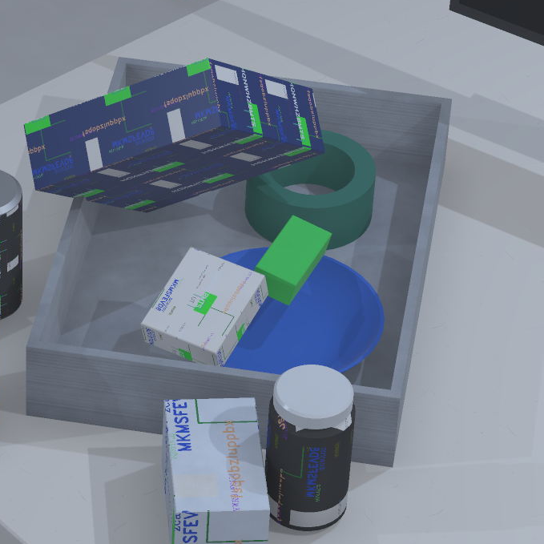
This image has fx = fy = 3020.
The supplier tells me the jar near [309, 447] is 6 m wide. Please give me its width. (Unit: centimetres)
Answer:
That 6 m doesn't fit this picture. I'd estimate 6 centimetres.
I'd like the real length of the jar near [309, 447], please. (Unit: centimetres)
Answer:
~13 centimetres.
